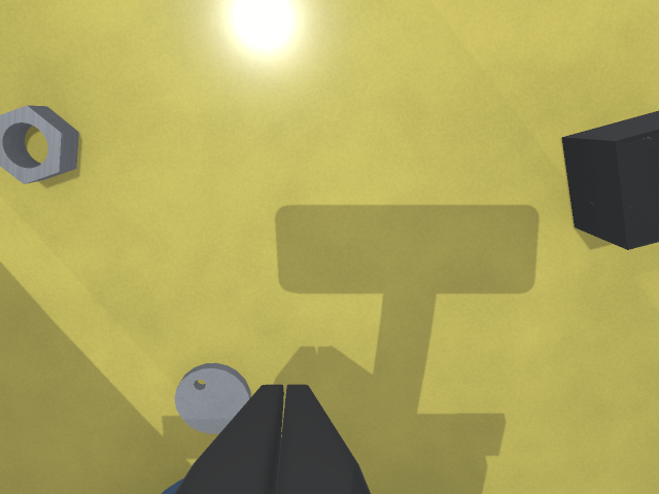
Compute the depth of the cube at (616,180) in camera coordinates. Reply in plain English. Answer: Its depth is about 121 millimetres.
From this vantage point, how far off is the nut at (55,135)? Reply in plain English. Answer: The depth is 132 millimetres.
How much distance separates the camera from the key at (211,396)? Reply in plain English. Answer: 161 millimetres or so.
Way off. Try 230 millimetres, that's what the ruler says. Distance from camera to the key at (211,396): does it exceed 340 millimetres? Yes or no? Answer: No
